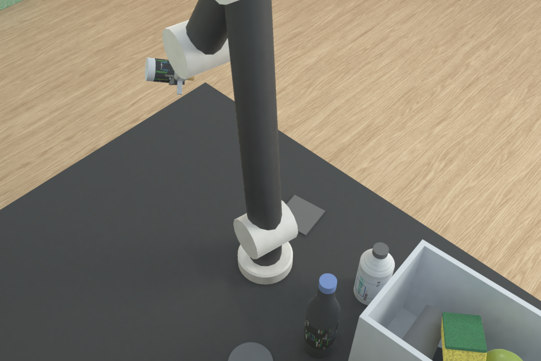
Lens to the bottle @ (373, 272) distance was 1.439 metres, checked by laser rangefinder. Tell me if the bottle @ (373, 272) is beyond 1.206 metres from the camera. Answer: Yes.
